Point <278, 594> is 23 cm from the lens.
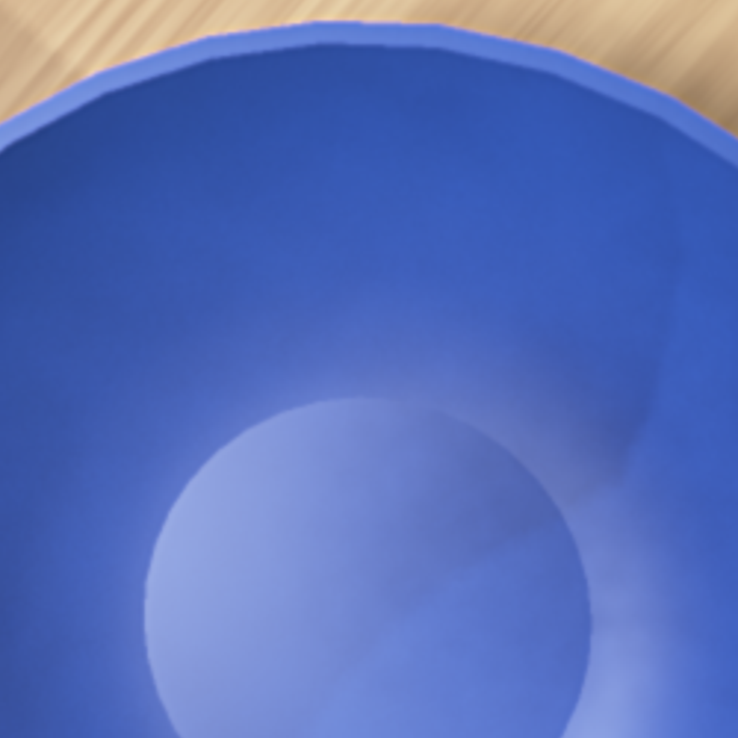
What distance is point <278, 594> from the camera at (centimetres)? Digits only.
23
